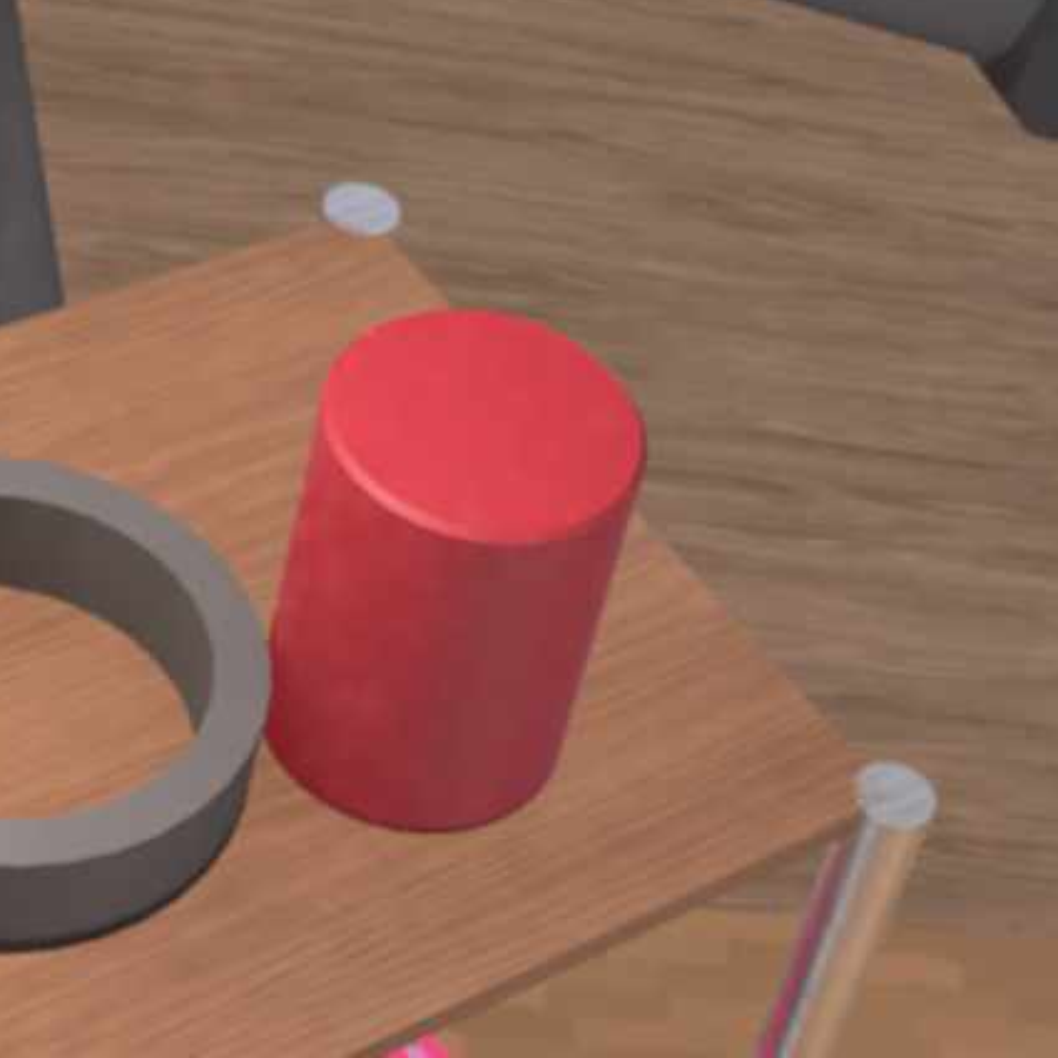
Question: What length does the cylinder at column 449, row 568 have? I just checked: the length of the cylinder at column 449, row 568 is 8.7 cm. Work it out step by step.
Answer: Actual span ≈ 8.7 cm (from the question)
No estimate is needed, so the answer is 8.7 cm.
